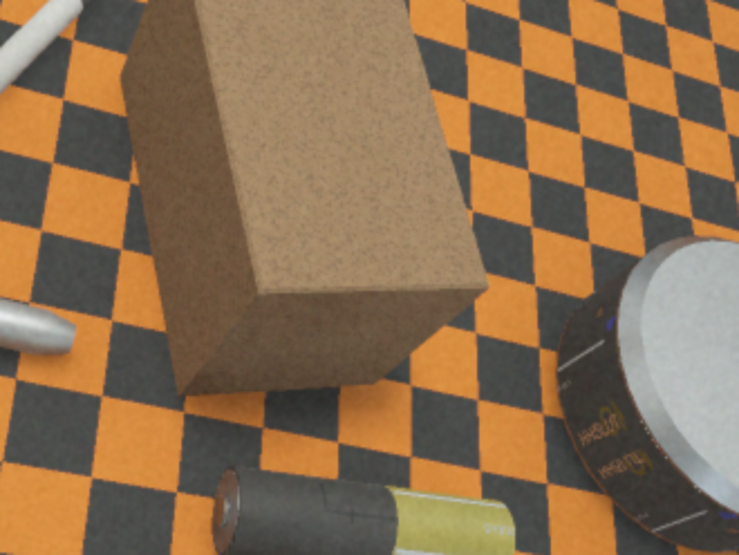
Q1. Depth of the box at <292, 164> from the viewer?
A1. ~0.224 meters

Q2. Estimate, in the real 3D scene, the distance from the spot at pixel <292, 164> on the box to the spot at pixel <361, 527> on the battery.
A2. ~0.082 meters

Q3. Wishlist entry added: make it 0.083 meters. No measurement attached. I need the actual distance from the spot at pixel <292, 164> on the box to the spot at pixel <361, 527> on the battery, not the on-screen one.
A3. ~0.082 meters

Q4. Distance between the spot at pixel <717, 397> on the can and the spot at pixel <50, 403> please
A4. ~0.169 meters

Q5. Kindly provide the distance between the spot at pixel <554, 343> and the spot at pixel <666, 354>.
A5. ~0.04 meters

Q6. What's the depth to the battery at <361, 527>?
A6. ~0.233 meters

